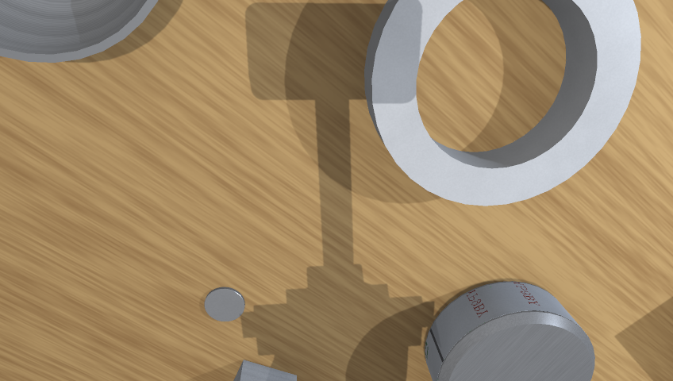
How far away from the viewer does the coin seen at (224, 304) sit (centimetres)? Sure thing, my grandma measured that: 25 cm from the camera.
25 cm.
